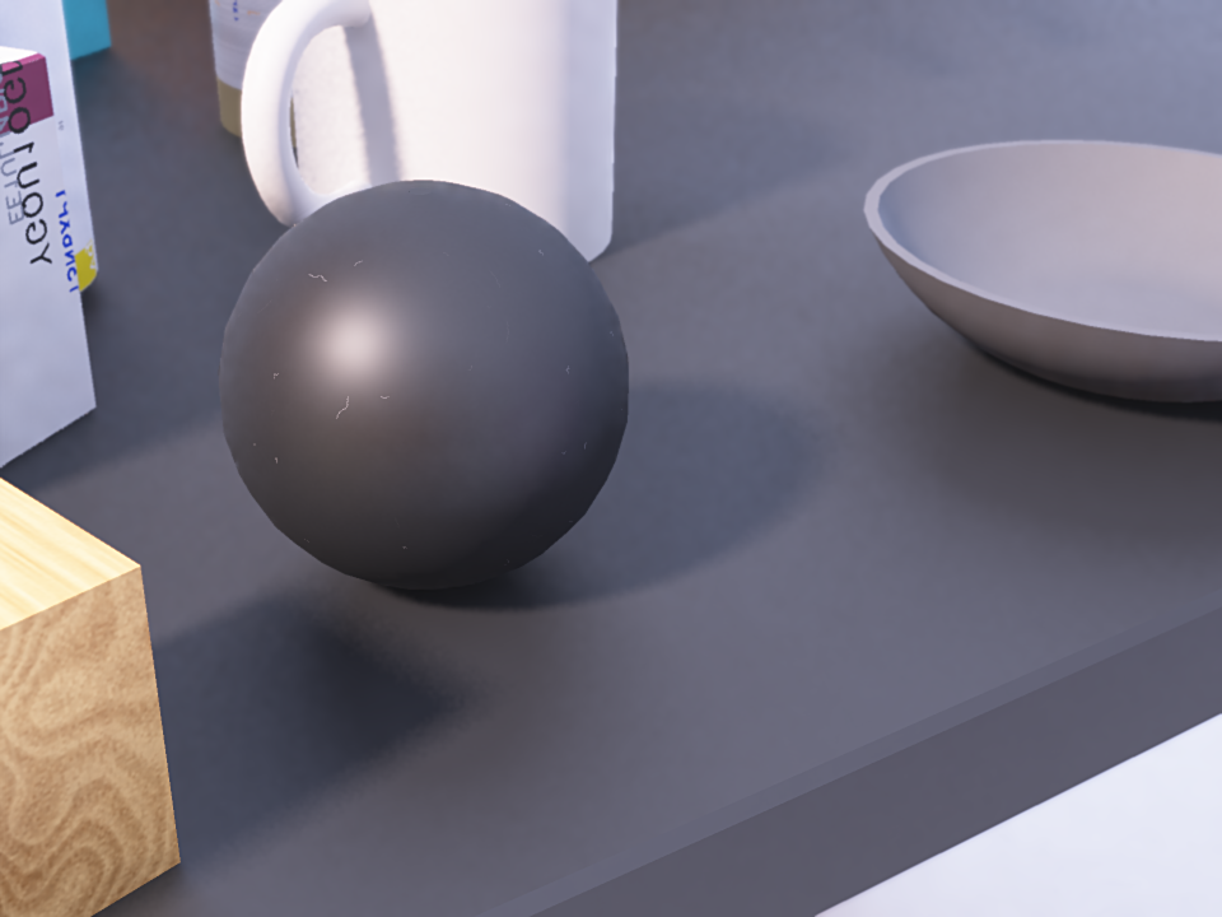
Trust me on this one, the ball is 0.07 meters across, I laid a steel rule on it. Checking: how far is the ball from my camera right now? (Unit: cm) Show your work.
Physical size = 7.0 cm (from the question)
Endpoints: (219, 384), (628, 384)
Size in pixels = 628 − 219 = 409 px
Focal length ≈ 1640 px
Distance from the camera = focal length × physical size / size in pixels = 1640 × 7.0 / 409 = 28.1 cm
